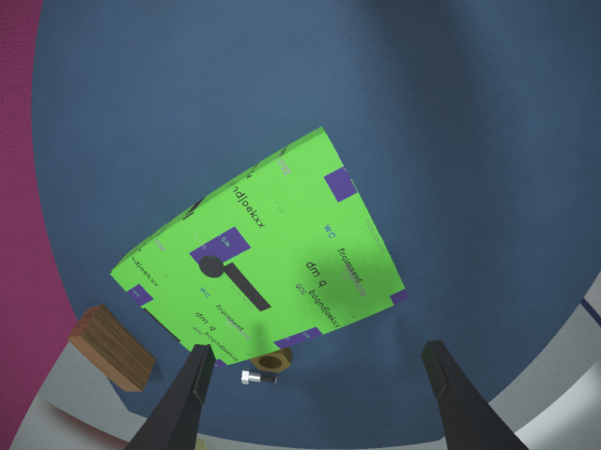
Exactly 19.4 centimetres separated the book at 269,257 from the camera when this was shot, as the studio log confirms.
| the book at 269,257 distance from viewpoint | 19.4 centimetres. |
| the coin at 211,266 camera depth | 19.7 centimetres. |
